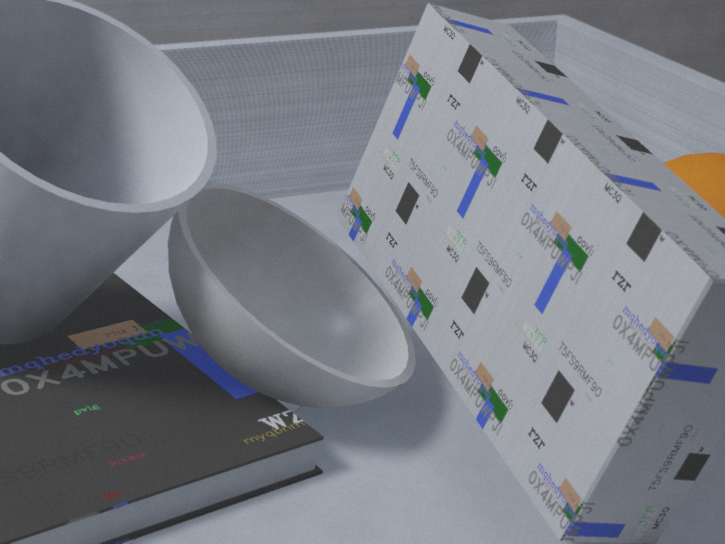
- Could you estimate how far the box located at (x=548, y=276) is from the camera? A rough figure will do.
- about 37cm
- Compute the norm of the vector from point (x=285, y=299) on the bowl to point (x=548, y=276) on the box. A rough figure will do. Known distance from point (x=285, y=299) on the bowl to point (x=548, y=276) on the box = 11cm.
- 11cm
